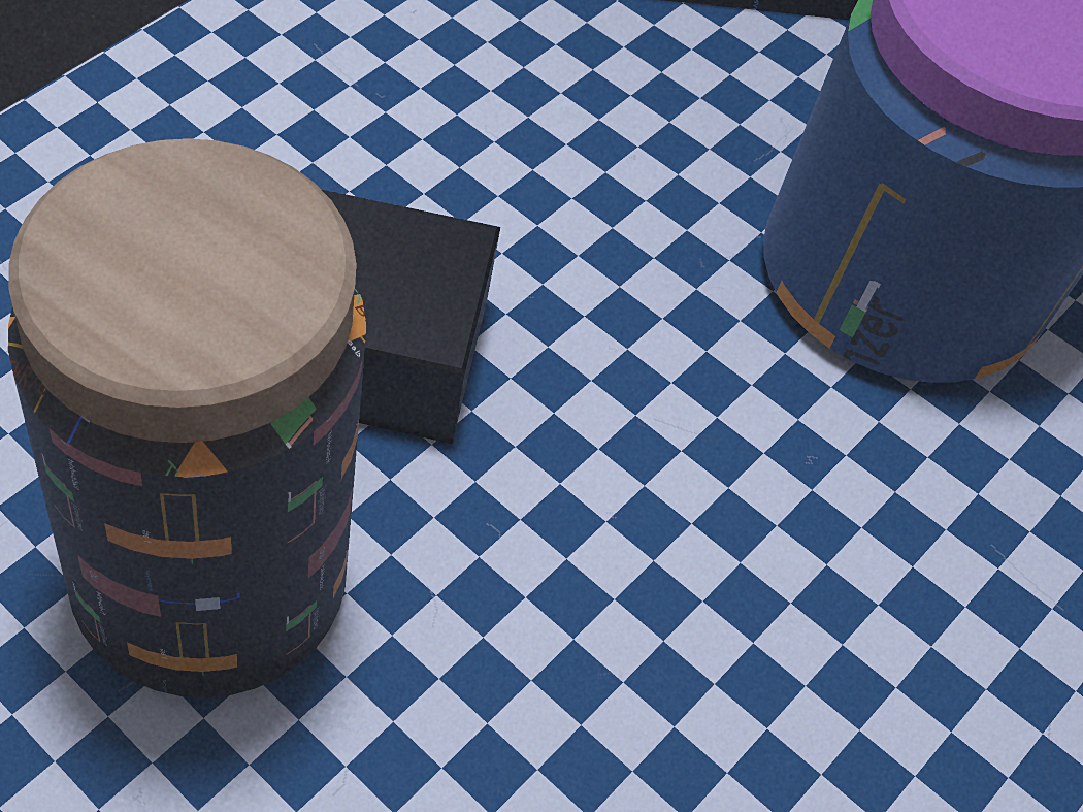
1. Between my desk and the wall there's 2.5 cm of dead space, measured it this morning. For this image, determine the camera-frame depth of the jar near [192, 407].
25.4 cm
